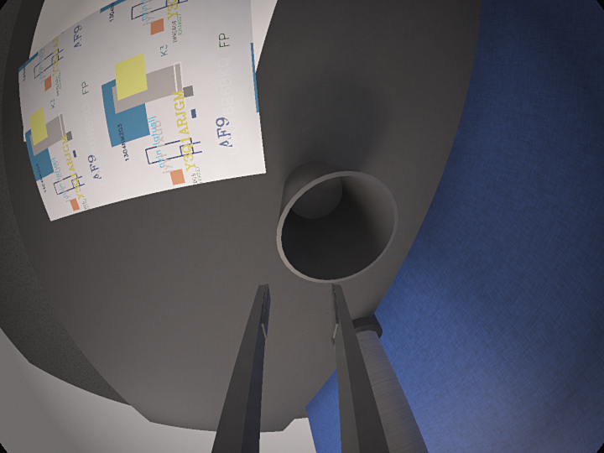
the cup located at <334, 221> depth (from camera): 23 cm
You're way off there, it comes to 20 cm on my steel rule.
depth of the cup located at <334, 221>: 20 cm
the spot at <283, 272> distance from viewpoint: 24 cm
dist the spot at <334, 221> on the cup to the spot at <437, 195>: 26 cm
